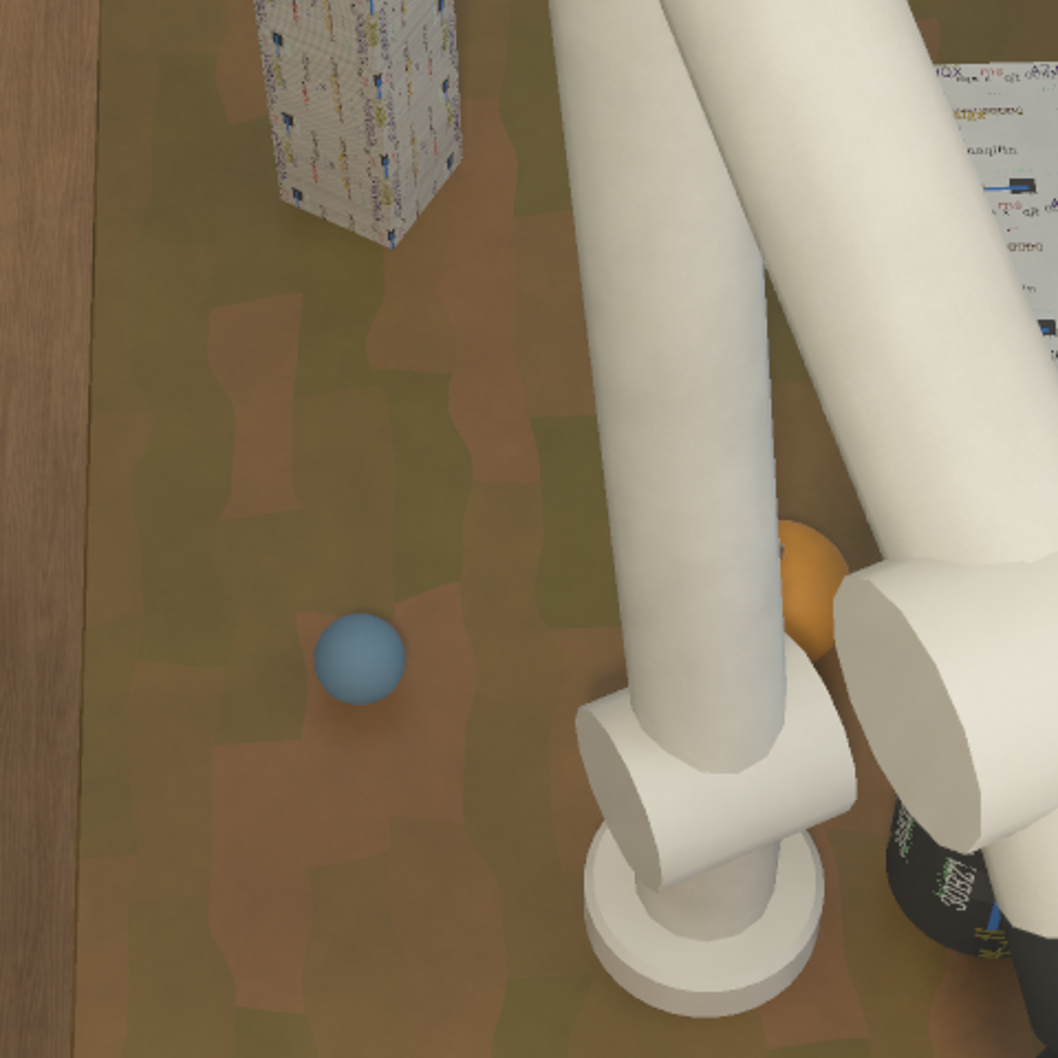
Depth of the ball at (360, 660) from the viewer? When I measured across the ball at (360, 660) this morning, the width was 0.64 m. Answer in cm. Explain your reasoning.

0.64 m can't be right, so I'll go by the picture.
Real span ≈ 4.1 cm
Endpoints: (321, 639), (399, 679)
Apparent span = √((399 - 321)² + (679 - 639)²) = 88 px
Focal length ≈ 2790 px
Depth = focal length · real span / apparent span = 2790 · 4.1 / 88 = 130.0 cm
